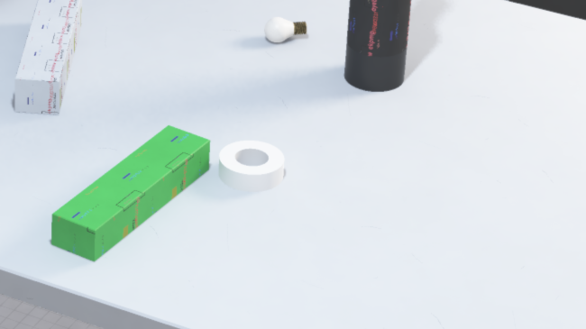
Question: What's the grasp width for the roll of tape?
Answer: About 0.06 meters.

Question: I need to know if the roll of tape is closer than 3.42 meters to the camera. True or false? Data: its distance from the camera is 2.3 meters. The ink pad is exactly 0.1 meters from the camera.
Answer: true

